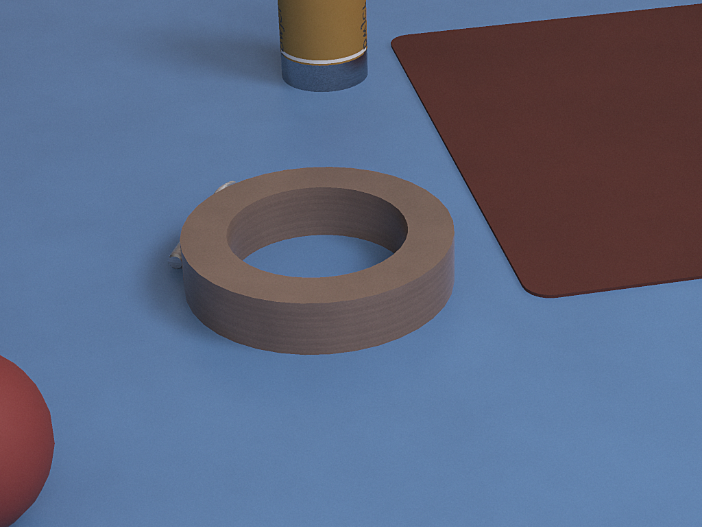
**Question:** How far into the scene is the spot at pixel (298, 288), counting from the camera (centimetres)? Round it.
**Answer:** 66 centimeters.

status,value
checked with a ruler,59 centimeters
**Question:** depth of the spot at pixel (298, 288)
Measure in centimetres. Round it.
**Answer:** 59 centimeters.

